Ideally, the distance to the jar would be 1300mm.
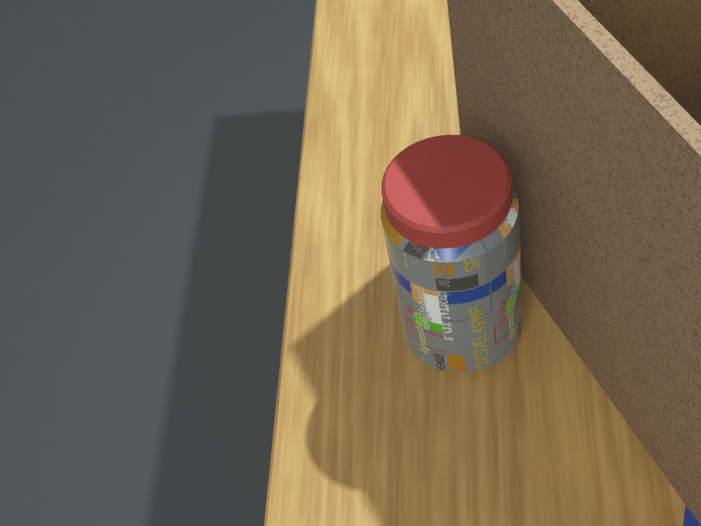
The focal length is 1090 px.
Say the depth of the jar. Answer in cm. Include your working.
Actual span ≈ 6.3 cm
Endpoints: (389, 256), (520, 251)
Span in the image = sqrt((520 - 389)^2 + (256 - 251)^2) = 131 px
Distance from the camera = focal length * actual span / span in the image = 1090 * 6.3 / 131 = 52.4 cm
